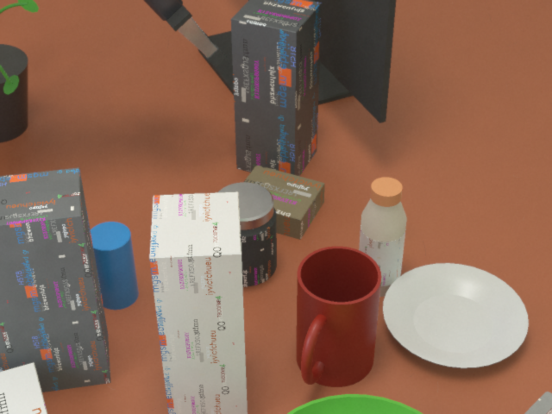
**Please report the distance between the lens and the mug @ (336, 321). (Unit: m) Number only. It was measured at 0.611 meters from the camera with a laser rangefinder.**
0.611

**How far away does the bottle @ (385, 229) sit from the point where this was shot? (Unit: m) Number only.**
0.678

